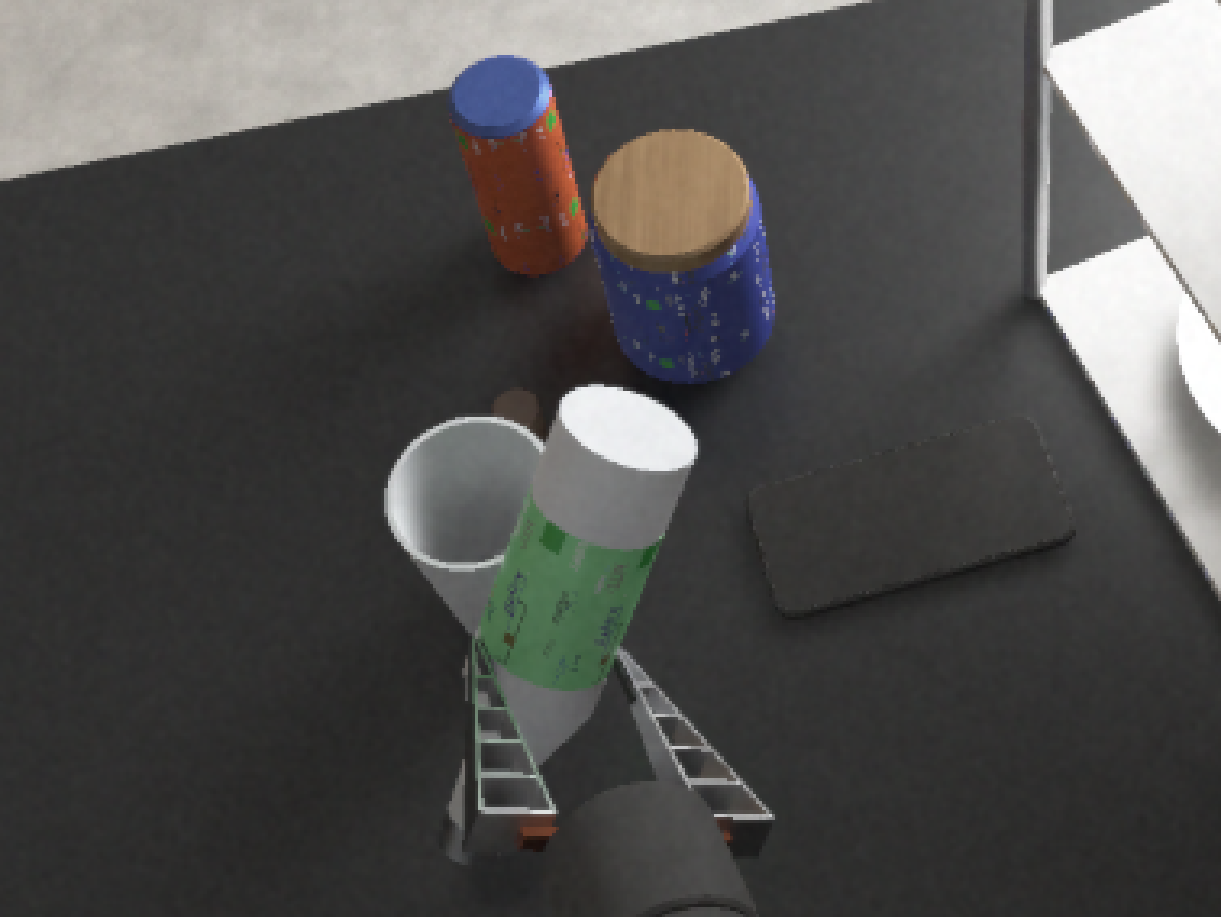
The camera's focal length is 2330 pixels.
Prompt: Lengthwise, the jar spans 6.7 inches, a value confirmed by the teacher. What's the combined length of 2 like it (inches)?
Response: 13.4 inches.

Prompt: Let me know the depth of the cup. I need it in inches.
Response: About 57.6 inches.

